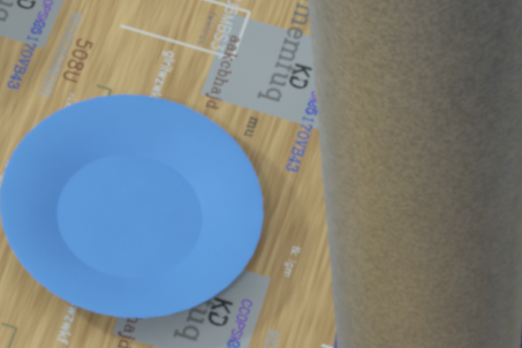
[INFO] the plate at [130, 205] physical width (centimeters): 14
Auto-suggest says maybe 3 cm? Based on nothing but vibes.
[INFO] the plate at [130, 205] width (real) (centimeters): 14
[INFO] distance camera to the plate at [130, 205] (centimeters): 100
